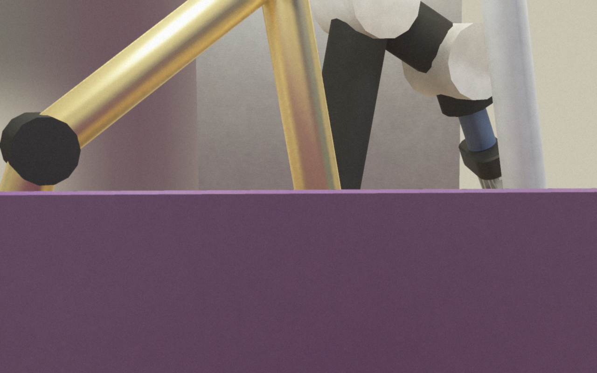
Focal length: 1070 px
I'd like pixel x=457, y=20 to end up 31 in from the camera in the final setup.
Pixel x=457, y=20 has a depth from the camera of 97.6 in.
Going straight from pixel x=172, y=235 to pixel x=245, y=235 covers 2.3 in.
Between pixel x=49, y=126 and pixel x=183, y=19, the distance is 7.3 in.
